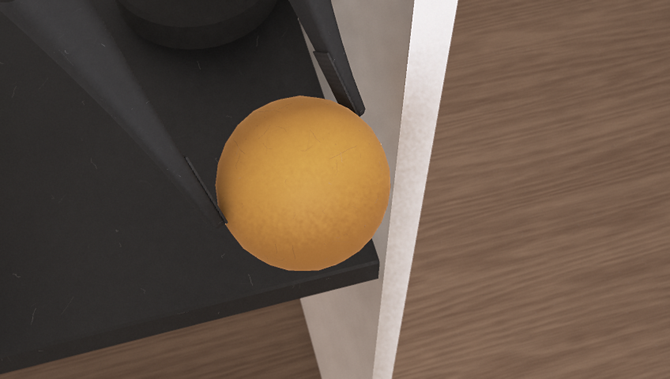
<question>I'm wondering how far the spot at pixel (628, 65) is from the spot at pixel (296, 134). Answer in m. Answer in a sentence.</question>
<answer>In the real scene, the spot at pixel (296, 134) and the spot at pixel (628, 65) are separated by 1.715 m, point to point.</answer>
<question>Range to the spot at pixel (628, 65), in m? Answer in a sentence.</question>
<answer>In camera coordinates, the spot at pixel (628, 65) has a depth of 1.869 m.</answer>
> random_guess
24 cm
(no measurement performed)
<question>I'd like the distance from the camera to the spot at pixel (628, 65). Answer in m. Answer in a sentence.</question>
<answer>The distance from the camera to the spot at pixel (628, 65) is 1.869 m.</answer>
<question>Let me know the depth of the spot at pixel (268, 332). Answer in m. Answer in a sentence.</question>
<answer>The distance between the lens and the spot at pixel (268, 332) is 1.535 m.</answer>
